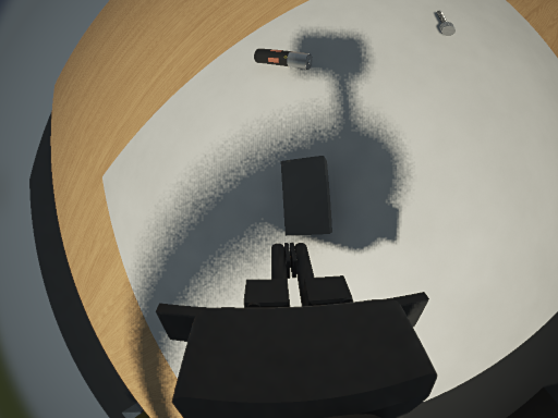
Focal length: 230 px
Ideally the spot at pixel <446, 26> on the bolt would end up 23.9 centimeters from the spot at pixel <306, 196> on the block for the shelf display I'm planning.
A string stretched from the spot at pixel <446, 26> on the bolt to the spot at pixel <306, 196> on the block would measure 19.5 centimeters.
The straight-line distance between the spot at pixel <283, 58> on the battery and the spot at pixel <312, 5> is 8.6 centimeters.
